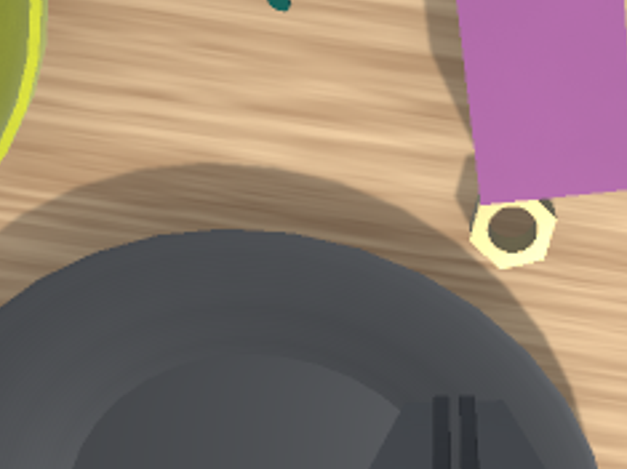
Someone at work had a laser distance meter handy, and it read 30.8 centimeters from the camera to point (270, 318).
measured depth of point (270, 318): 30.8 centimeters
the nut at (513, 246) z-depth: 29.2 centimeters
